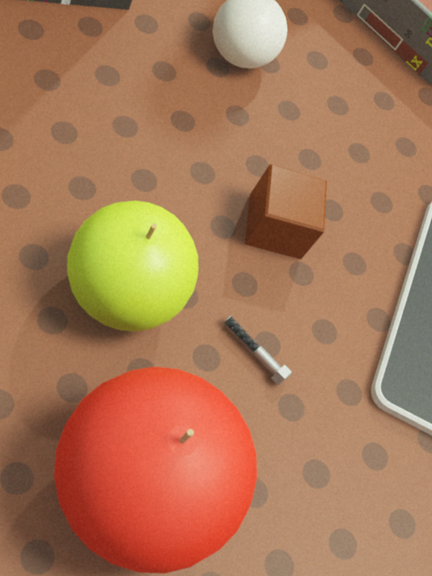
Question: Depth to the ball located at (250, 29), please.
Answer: I'd estimate 50.8 cm.

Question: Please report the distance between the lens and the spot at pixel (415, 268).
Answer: About 50.7 cm from the camera.

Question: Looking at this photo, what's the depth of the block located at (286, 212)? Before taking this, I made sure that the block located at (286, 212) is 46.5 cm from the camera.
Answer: That's 46.5 cm.

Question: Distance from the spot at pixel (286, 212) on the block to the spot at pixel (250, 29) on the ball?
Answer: Straight line: 11.5 cm.

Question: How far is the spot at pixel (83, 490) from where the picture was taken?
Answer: The depth is 34.5 cm.

